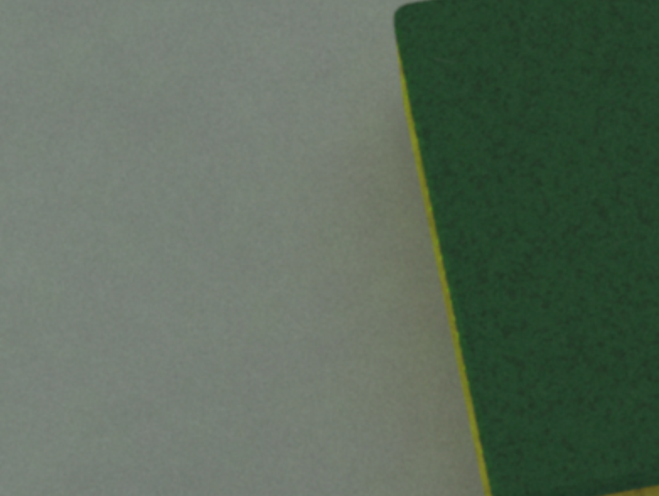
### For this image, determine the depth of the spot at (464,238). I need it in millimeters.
529 mm

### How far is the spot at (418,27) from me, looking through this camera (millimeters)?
549 mm

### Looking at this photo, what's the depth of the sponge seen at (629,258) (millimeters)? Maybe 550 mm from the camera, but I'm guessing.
524 mm

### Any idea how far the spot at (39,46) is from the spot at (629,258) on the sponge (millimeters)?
135 mm

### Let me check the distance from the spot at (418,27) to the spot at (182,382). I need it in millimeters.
78 mm

